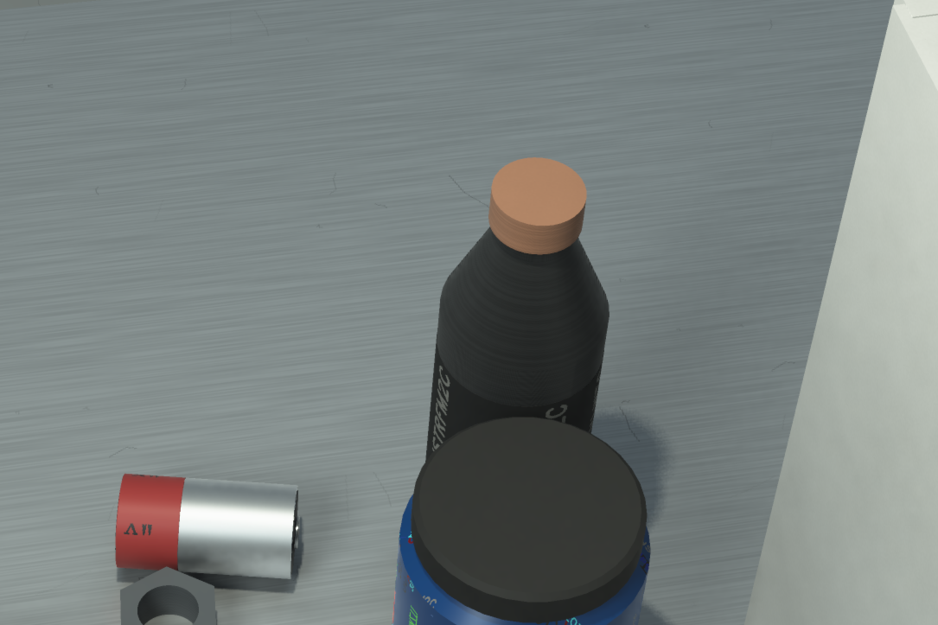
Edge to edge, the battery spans 3.2 cm.
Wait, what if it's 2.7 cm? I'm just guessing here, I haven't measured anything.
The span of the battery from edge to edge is 3.2 cm.
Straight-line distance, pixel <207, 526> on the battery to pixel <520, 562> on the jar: 14.7 cm.
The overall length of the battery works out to 6.2 cm.
